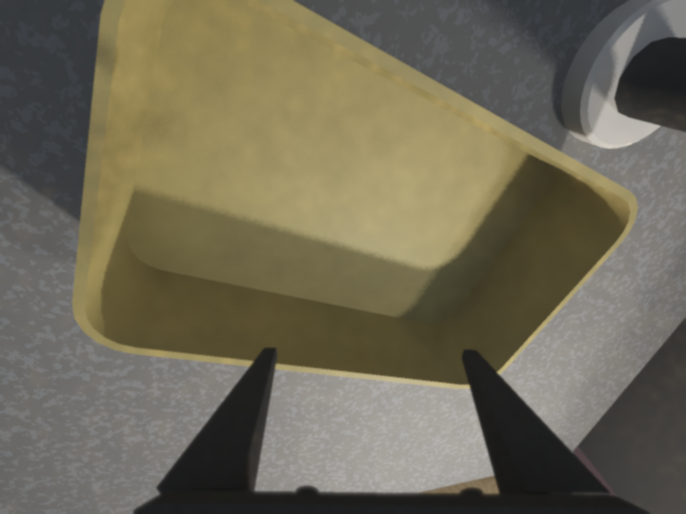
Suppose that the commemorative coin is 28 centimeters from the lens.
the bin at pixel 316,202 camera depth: 23.6 centimeters
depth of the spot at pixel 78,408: 29.5 centimeters
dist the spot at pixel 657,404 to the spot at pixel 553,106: 55 centimeters
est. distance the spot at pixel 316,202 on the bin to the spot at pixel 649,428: 65.8 centimeters
